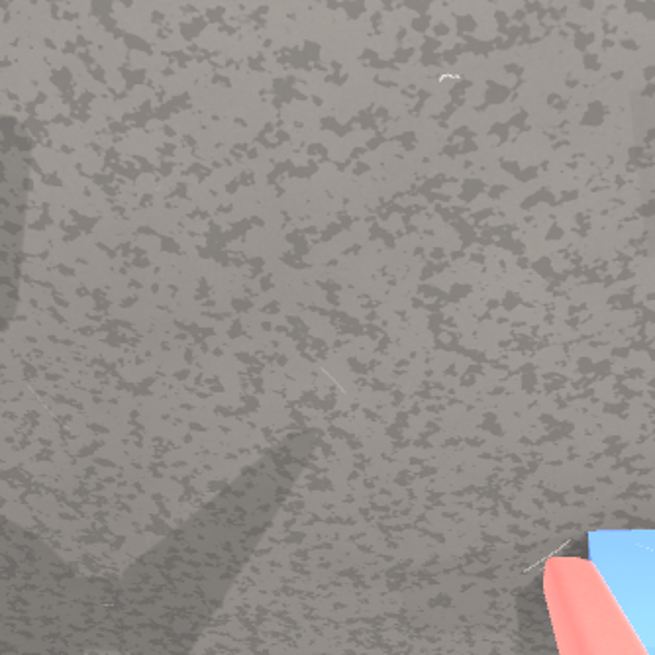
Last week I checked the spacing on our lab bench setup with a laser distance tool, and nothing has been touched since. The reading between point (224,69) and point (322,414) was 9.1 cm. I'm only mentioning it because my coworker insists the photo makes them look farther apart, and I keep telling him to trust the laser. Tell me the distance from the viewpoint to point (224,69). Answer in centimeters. That's 18.2 cm.
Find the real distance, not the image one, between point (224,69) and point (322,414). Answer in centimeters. 9.1 cm
